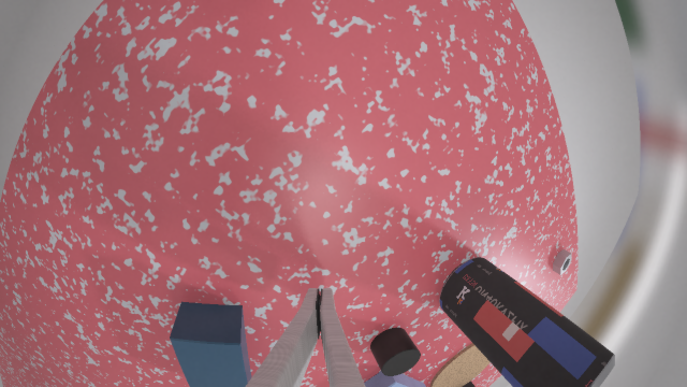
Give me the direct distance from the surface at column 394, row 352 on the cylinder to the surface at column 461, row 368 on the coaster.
~15.5 centimeters.
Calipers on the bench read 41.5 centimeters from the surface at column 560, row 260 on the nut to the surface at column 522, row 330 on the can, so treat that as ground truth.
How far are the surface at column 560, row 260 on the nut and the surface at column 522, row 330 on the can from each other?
41.5 centimeters.
